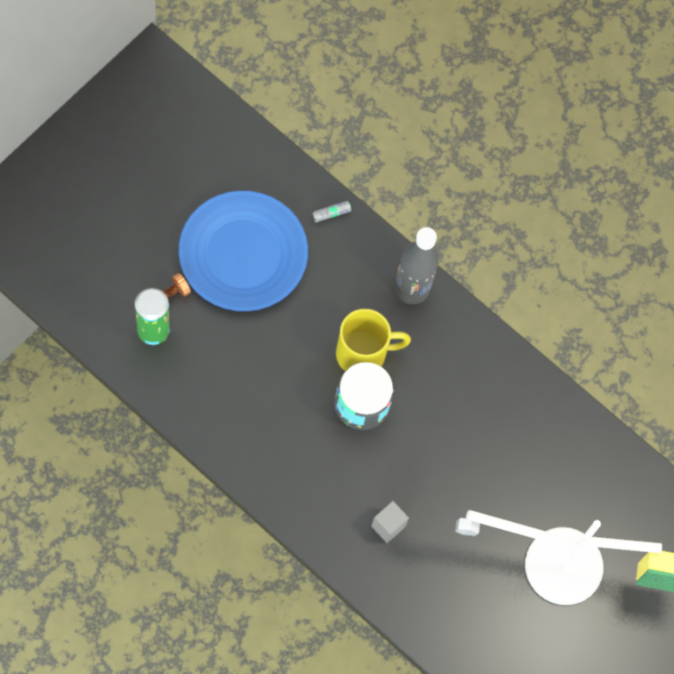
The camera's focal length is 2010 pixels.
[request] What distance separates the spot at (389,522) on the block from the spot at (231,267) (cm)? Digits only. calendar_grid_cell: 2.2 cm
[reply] 52
